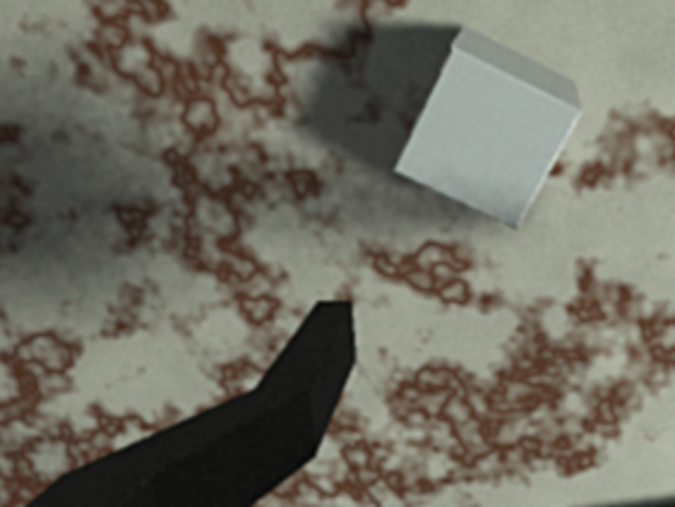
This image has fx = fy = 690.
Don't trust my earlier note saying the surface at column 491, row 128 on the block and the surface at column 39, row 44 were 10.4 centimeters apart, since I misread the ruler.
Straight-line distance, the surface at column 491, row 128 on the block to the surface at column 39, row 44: 13.1 centimeters.
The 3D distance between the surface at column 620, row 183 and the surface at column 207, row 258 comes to 12.5 centimeters.
